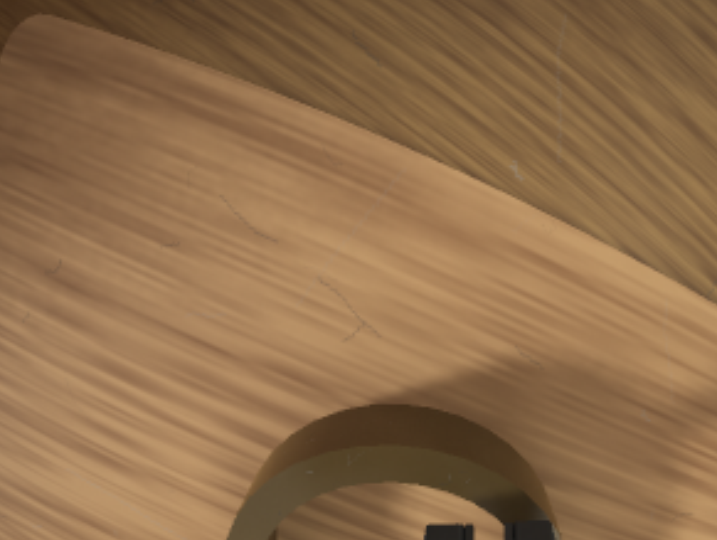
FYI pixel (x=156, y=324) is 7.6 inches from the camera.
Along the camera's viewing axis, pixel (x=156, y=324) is 7.6 inches out.
